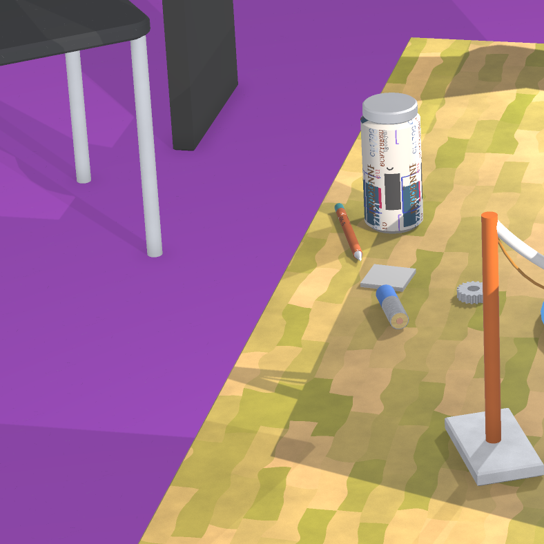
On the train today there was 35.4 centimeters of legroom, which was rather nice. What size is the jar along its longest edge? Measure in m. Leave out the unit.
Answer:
0.16
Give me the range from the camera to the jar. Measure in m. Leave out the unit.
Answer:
3.1
